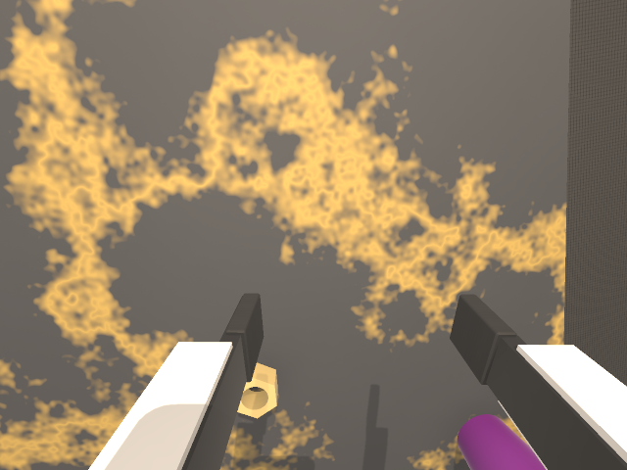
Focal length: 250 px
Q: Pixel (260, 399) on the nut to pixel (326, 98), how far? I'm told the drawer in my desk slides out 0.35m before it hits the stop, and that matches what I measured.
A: Approximately 0.23m
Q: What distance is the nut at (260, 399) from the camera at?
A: Approximately 0.2m
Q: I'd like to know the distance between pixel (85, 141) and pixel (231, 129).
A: Approximately 0.09m
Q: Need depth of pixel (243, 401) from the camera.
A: Approximately 0.19m
